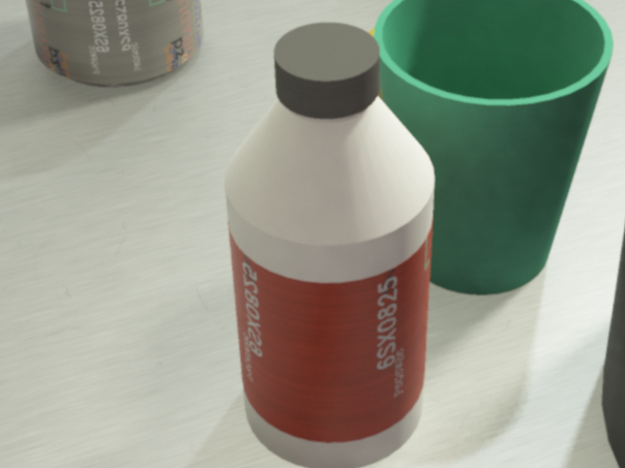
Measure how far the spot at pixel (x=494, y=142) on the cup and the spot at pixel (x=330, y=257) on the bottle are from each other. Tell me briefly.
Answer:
Just about 9.4 cm.
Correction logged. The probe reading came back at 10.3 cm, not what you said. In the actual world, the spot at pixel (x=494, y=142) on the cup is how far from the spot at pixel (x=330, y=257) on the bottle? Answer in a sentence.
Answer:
It comes to 10.3 cm.
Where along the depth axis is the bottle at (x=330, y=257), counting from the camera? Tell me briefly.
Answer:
40.7 cm.
